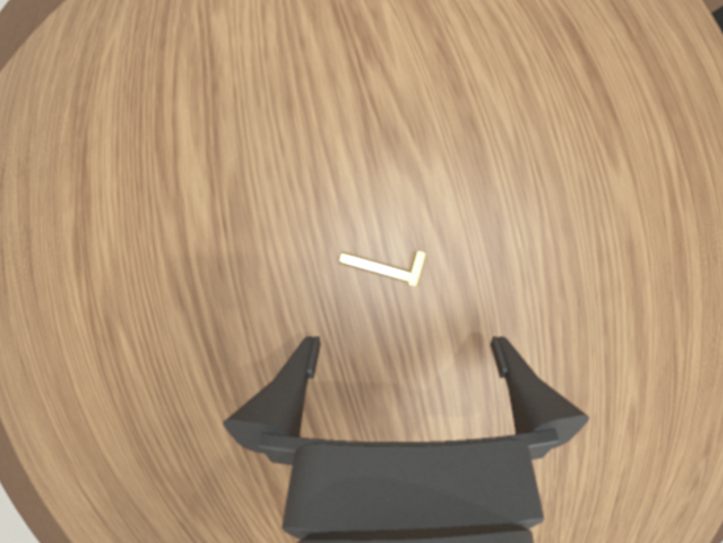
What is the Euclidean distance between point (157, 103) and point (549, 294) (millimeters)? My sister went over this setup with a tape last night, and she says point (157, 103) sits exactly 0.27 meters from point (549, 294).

270 mm.

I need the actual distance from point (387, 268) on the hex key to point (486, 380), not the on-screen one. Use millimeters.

83 mm.

